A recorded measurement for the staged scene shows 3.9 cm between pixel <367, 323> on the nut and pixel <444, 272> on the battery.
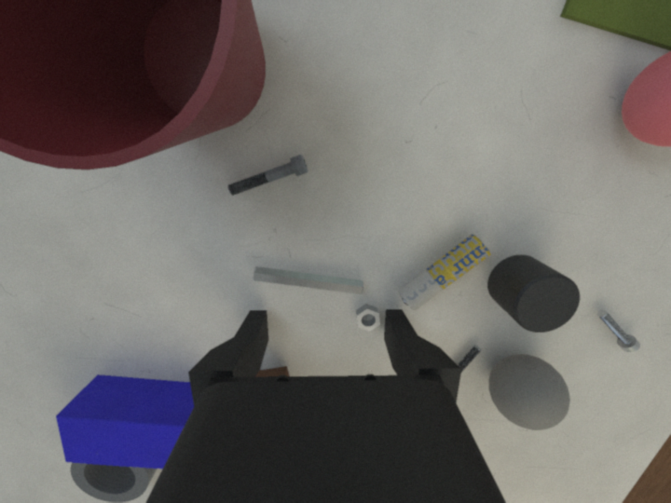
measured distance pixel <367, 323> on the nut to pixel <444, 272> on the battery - 3.9 cm.
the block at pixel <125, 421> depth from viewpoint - 12.6 cm.
